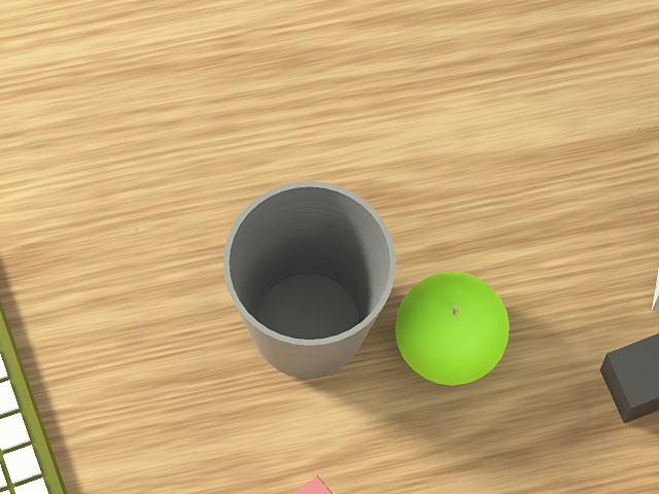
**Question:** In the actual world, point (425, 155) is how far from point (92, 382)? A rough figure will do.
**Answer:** 0.2m

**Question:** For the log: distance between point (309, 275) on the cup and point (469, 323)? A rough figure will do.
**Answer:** 0.1m

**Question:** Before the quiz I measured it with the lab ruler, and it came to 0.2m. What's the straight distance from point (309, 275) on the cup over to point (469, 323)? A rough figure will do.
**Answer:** 0.2m

